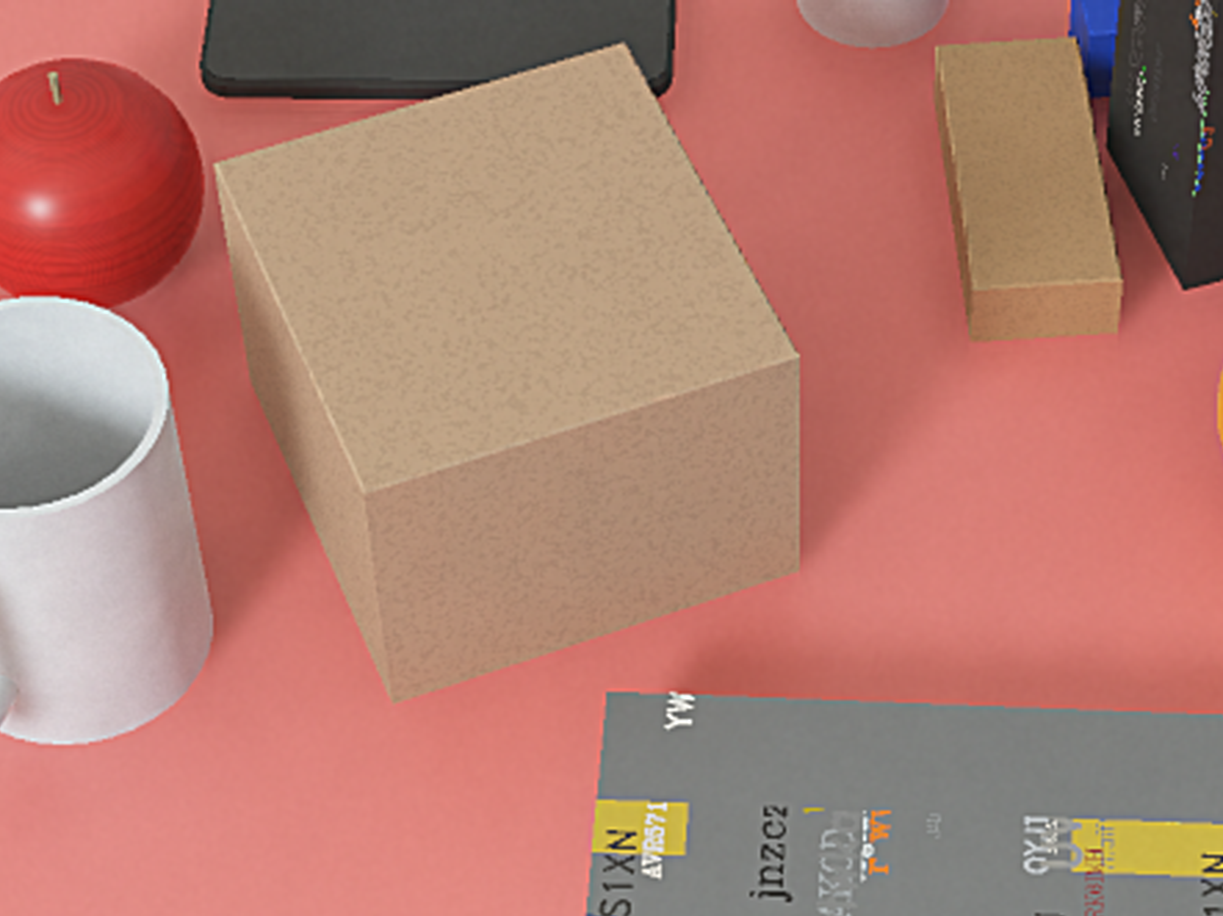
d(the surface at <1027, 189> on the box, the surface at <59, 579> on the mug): 319 millimeters
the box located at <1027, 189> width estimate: 46 millimeters
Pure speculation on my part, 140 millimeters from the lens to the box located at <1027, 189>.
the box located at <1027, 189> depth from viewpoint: 1135 millimeters
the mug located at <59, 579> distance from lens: 995 millimeters
